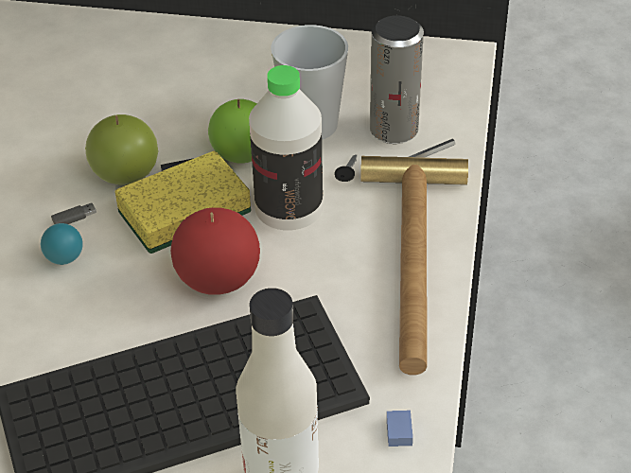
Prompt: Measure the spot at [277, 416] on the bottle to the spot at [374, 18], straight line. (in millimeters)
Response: 800 millimeters

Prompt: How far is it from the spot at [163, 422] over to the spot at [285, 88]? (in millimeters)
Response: 323 millimeters

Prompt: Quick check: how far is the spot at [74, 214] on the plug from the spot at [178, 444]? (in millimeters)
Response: 316 millimeters

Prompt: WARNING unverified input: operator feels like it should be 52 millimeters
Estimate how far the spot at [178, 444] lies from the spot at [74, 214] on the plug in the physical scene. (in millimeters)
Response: 316 millimeters

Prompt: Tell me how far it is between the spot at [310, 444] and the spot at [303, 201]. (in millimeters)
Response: 337 millimeters

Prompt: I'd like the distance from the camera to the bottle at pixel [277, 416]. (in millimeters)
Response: 909 millimeters

